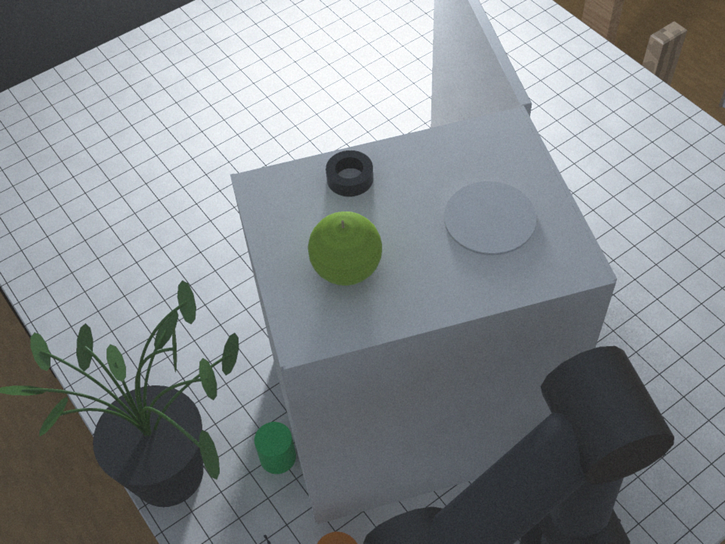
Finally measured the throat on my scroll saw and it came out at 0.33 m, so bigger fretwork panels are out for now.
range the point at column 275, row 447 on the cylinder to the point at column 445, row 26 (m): 0.66
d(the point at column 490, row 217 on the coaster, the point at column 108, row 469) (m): 0.59
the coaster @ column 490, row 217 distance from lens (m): 1.03
